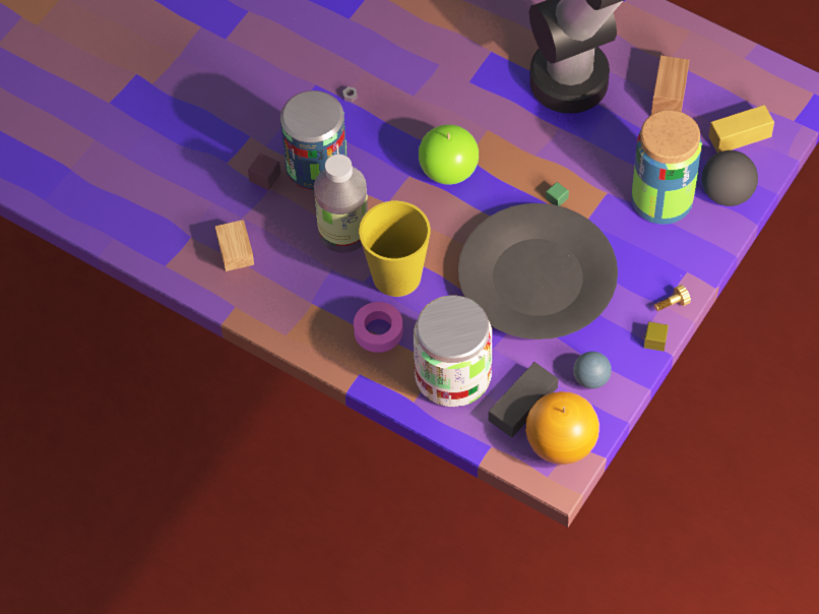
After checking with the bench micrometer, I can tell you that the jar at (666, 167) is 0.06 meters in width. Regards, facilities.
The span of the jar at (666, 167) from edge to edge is 0.06 meters.
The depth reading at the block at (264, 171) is 2.39 meters.
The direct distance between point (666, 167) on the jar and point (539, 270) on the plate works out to 0.17 meters.
